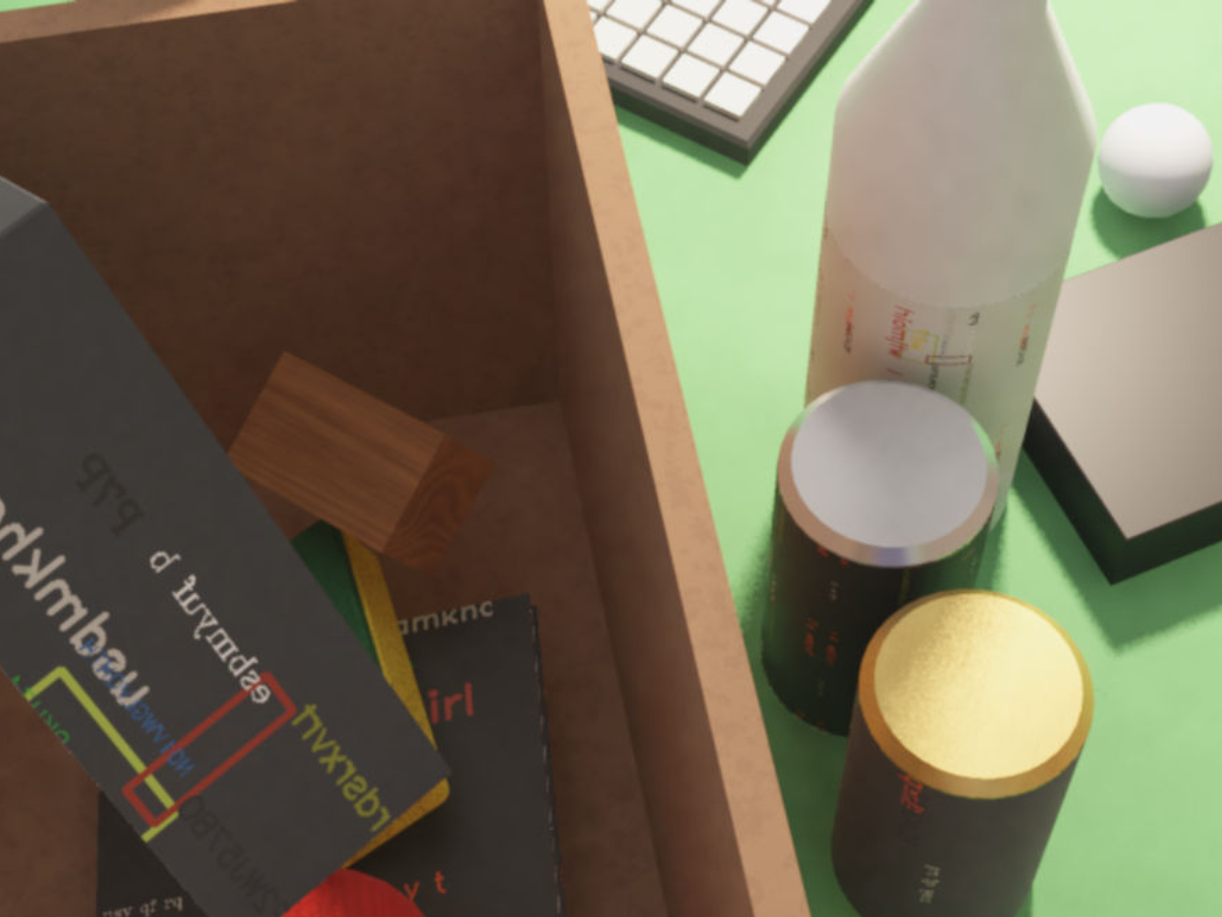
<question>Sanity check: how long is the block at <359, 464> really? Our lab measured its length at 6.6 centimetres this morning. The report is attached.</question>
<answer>6.6 centimetres</answer>
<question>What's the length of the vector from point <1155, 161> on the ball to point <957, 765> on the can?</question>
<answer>~26.6 centimetres</answer>
